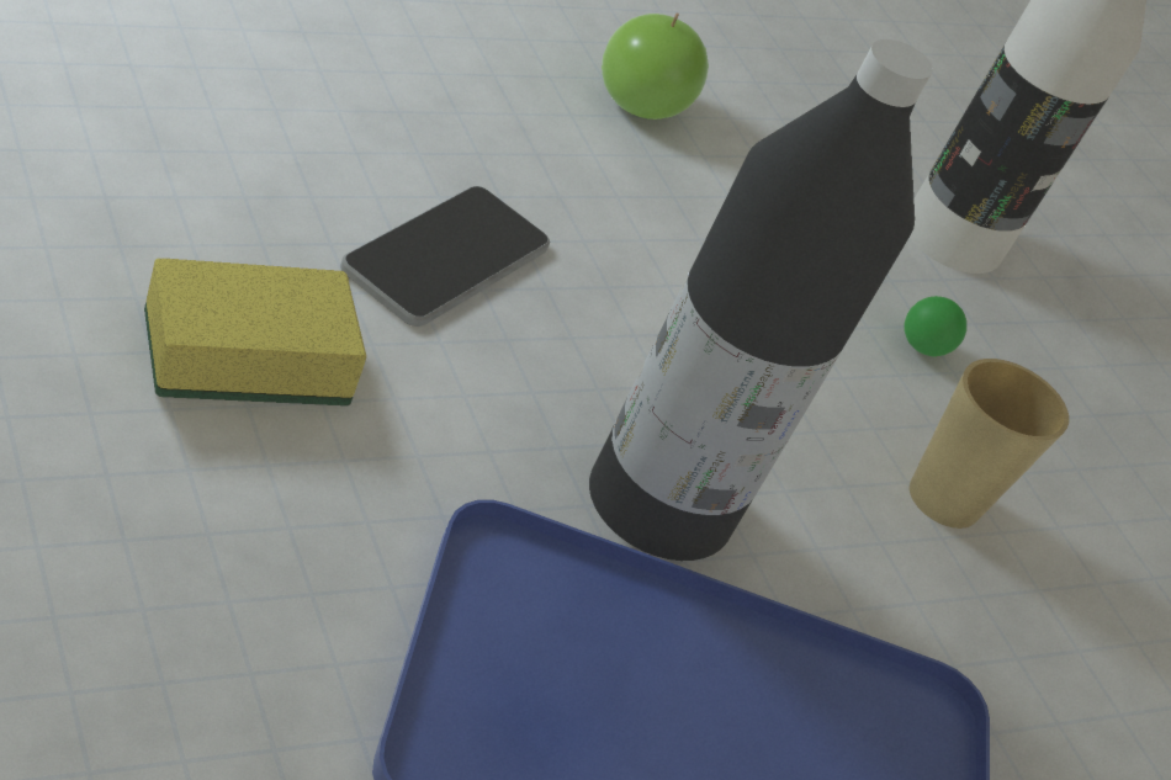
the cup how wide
around 0.057m
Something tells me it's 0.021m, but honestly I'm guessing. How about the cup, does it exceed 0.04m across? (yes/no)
yes
